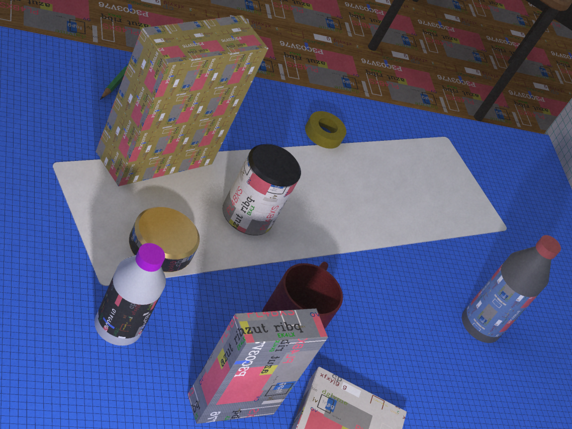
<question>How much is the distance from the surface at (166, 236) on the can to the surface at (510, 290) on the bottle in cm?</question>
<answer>46.1</answer>
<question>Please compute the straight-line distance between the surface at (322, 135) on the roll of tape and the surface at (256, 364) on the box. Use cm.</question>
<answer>54.8</answer>
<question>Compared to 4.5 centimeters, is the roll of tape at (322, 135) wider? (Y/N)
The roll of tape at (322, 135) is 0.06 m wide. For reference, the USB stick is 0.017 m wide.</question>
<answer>Y</answer>
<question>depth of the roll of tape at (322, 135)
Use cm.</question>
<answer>162.4</answer>
